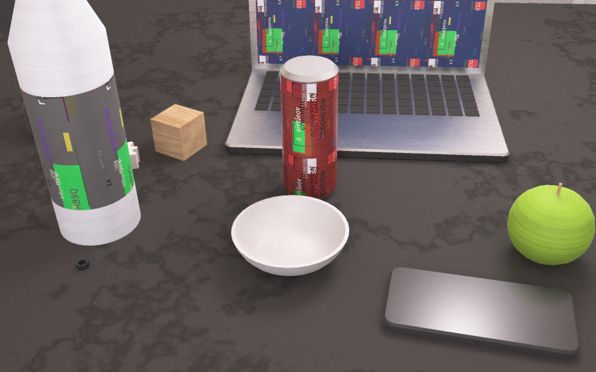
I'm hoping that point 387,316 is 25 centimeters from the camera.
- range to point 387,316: 50.5 centimeters
